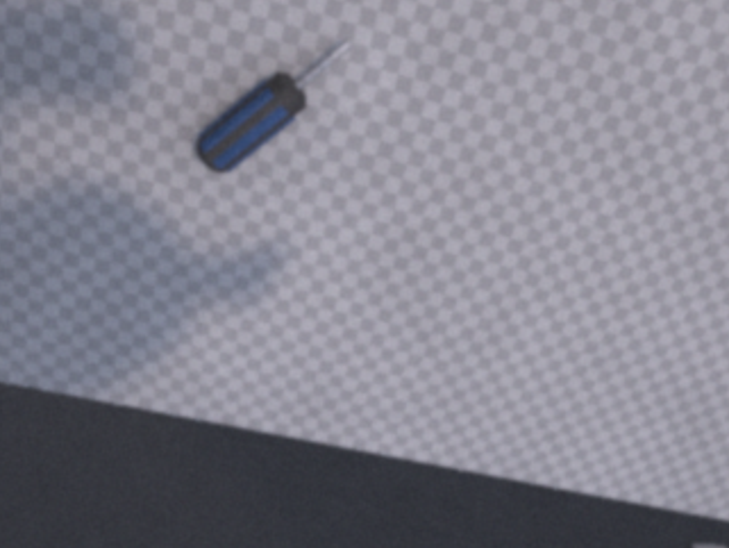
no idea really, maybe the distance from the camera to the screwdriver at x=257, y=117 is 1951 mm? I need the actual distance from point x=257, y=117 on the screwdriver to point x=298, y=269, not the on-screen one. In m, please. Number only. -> 0.089
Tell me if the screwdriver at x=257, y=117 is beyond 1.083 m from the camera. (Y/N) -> N.
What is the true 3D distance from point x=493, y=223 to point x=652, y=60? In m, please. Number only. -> 0.108
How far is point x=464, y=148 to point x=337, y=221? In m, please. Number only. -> 0.075
